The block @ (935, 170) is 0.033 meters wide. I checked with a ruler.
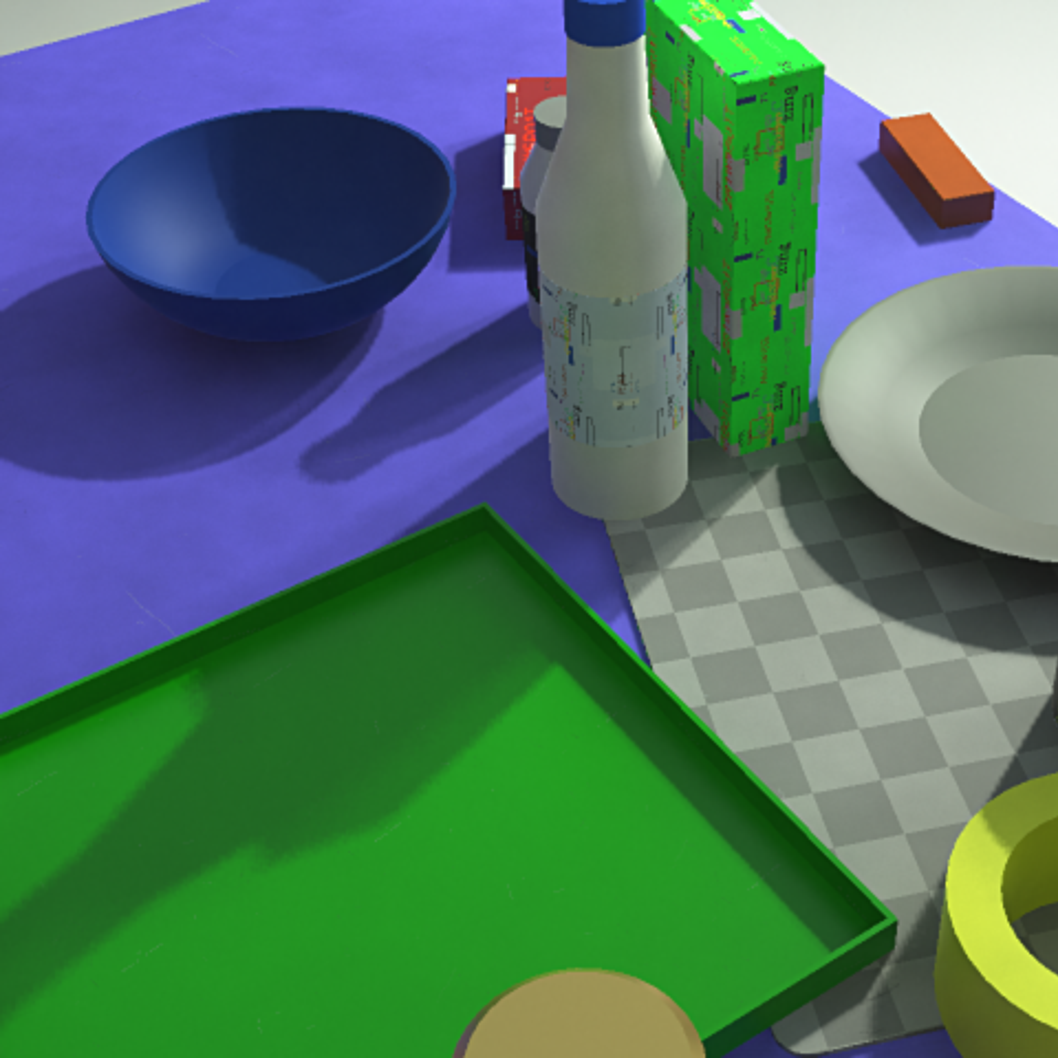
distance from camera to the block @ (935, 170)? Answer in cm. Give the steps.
Physical size ≈ 3.3 cm (as stated)
Opposite edges: (911, 189), (960, 151)
Size in pixels = √((960 − 911)² + (189 − 151)²) = 62 px
Focal length ≈ 1930 px
Distance = focal length × physical size / size in pixels = 1930 × 3.3 / 62 = 102.7 cm
